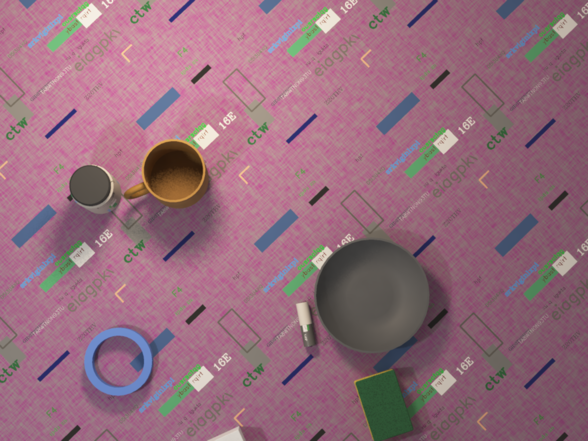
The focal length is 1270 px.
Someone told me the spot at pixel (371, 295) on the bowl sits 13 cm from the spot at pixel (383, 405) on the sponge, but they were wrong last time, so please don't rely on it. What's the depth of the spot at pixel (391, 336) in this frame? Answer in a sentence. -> The spot at pixel (391, 336) has a depth from the camera of 188 cm.
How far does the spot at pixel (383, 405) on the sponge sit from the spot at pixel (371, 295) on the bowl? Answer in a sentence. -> A straight line from the spot at pixel (371, 295) on the bowl to the spot at pixel (383, 405) on the sponge would be 16 cm long.
